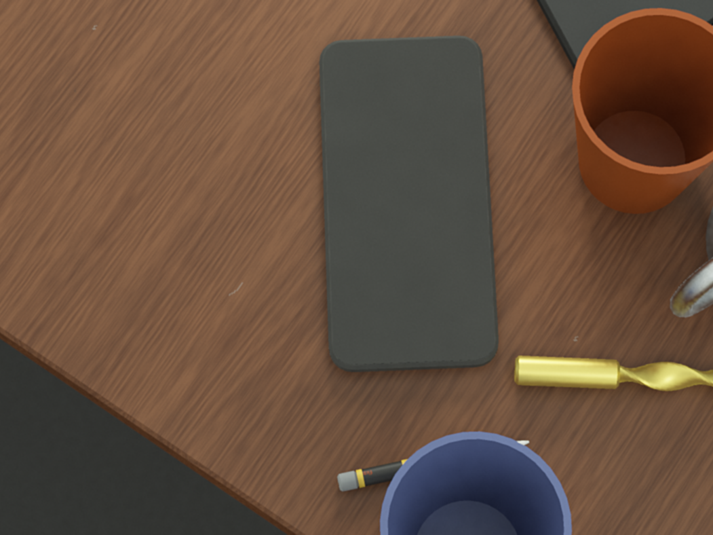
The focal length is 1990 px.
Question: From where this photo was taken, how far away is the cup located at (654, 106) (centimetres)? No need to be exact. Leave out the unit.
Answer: 91

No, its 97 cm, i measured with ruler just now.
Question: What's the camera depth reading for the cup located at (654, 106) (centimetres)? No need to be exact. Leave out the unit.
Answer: 97

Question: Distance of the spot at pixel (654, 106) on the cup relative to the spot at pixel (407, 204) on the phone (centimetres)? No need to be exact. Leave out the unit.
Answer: 13

